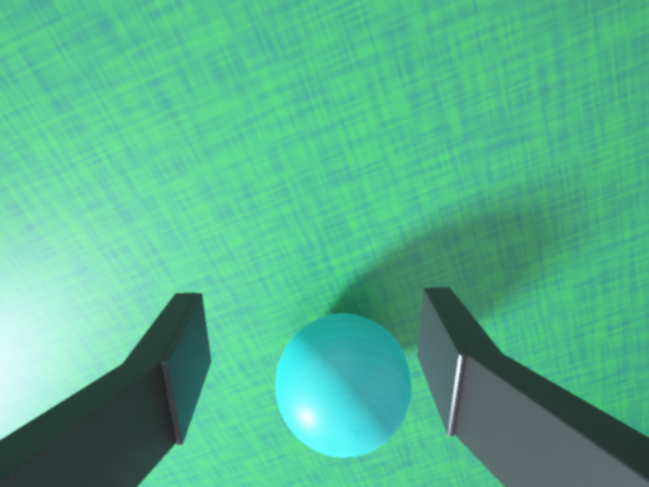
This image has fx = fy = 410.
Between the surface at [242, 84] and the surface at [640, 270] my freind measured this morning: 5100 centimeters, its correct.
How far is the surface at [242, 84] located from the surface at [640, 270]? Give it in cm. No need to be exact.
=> That 5100 centimeters doesn't fit this picture. I'd estimate 23 centimeters.
